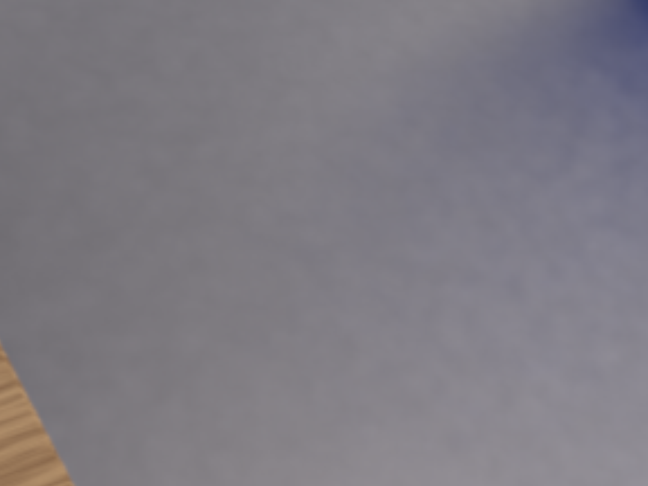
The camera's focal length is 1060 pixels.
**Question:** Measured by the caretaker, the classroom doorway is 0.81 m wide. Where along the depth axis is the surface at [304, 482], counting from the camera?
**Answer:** ~1.43 m

